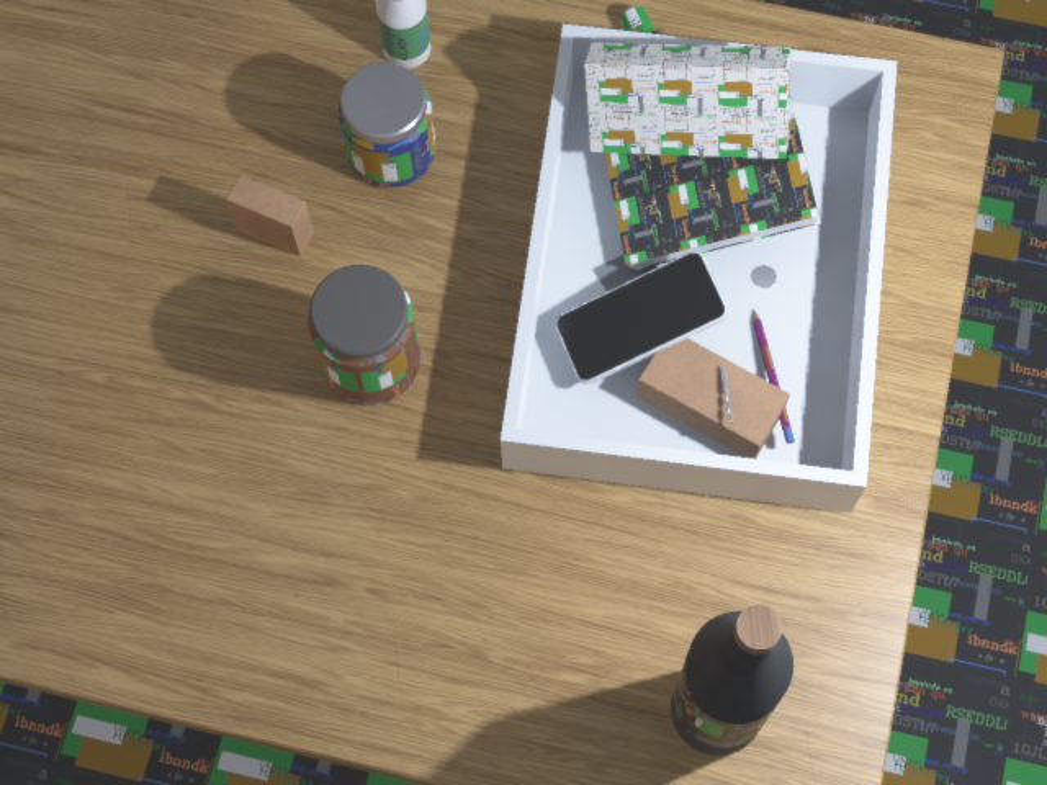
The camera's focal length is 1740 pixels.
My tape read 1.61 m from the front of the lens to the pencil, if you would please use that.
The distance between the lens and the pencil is 1.61 m.
